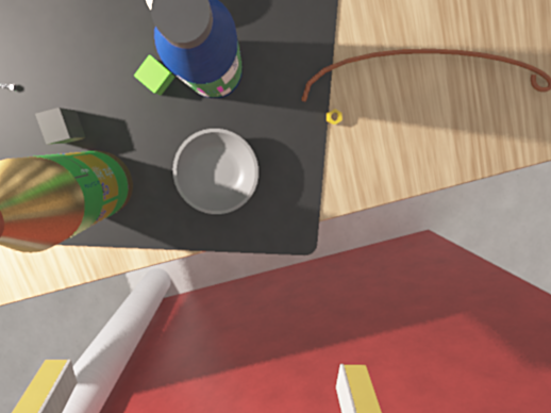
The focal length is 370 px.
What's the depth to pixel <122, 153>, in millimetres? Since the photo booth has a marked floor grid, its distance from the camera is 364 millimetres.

364 millimetres

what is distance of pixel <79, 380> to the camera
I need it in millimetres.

644 millimetres

